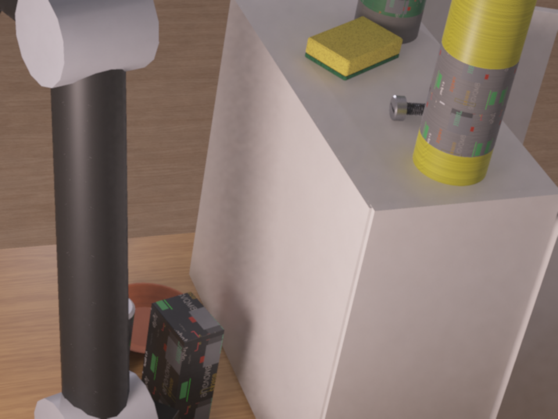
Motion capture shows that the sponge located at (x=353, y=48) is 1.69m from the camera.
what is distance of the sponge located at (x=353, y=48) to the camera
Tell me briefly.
The depth of the sponge located at (x=353, y=48) is 1.69m.
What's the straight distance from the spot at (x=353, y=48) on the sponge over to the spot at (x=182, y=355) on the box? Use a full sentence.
A straight line from the spot at (x=353, y=48) on the sponge to the spot at (x=182, y=355) on the box would be 0.42m long.
